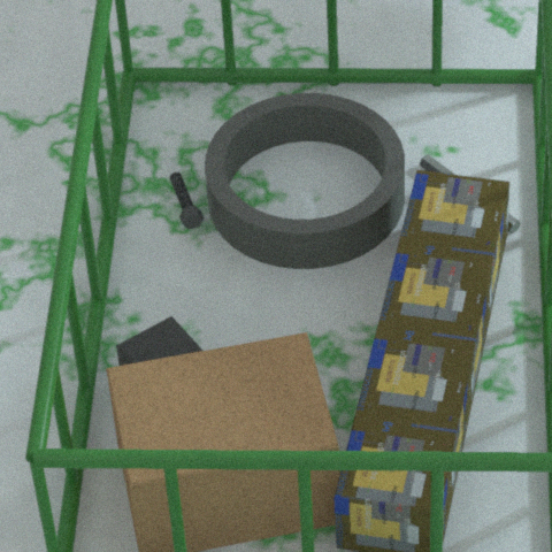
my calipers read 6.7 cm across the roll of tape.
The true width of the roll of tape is 6.7 cm.
